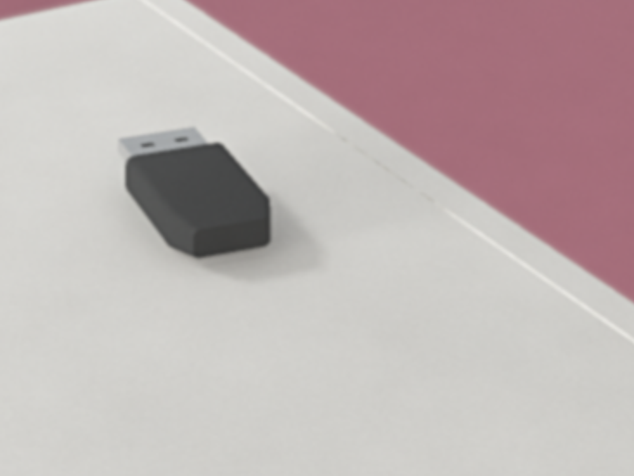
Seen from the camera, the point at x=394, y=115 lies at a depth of 295.6 centimetres.
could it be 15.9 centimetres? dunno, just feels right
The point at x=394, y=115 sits 295.6 centimetres from the camera.
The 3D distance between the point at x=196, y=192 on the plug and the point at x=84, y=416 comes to 5.7 centimetres.
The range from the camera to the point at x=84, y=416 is 30.6 centimetres.
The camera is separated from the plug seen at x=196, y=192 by 35.1 centimetres.
